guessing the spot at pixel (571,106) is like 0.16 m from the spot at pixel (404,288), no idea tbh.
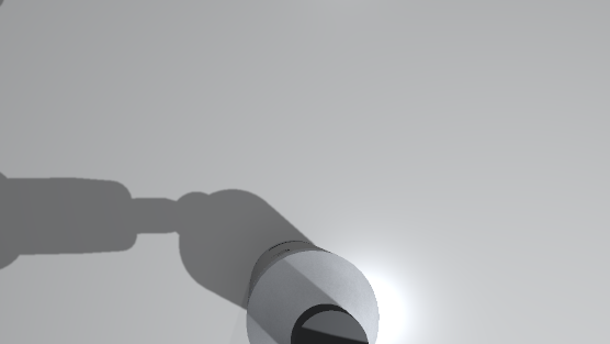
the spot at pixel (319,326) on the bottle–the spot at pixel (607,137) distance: 0.346 m
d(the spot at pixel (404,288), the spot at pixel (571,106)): 0.223 m
